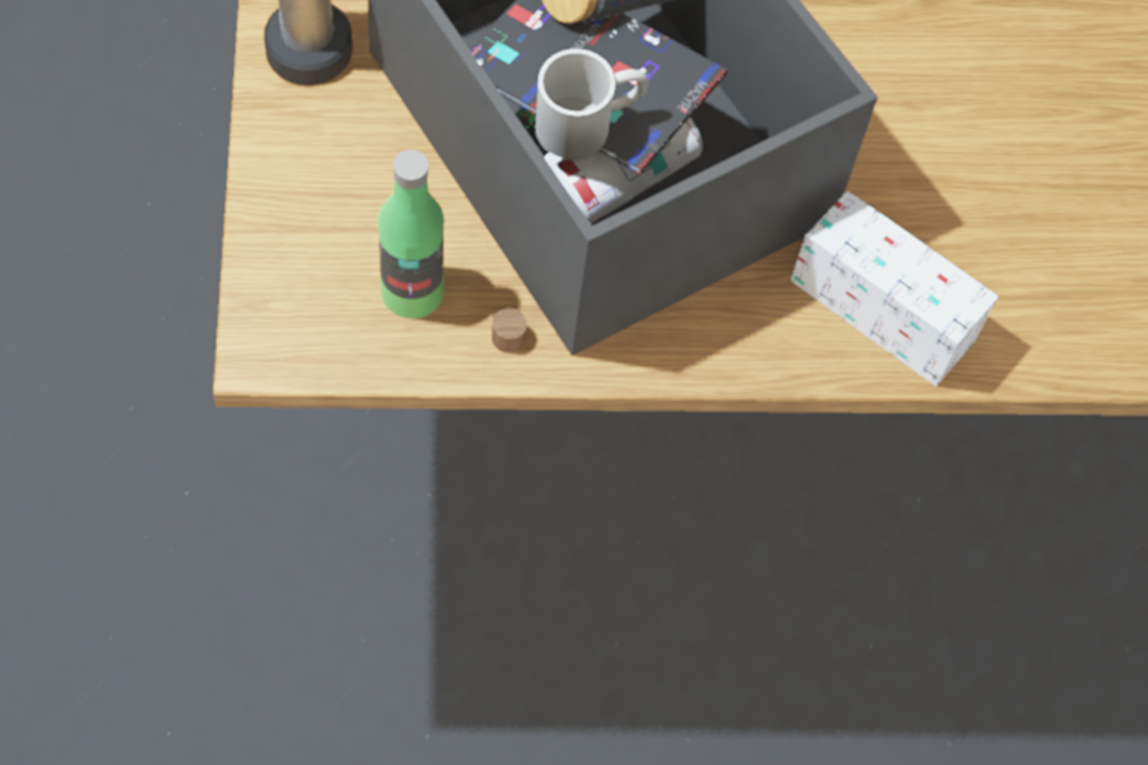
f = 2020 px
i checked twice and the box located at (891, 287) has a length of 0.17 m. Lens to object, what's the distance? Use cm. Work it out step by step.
Actual span = 17.0 cm (from the question)
Endpoints: (812, 229), (971, 344)
Span in the image = sqrt((971 - 812)^2 + (344 - 229)^2) = 196 px
Distance from the camera = focal length * actual span / span in the image = 2020 * 17.0 / 196 = 175.2 cm
